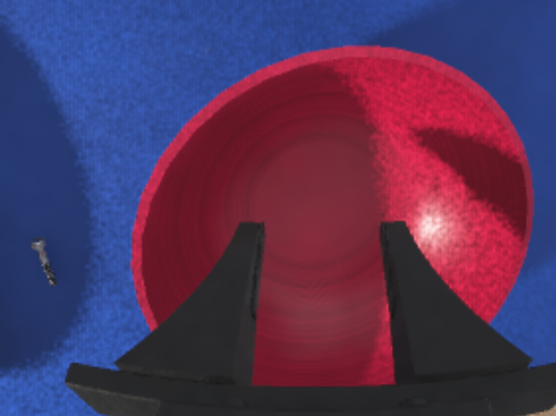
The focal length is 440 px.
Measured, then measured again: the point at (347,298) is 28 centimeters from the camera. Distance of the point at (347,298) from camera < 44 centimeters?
yes
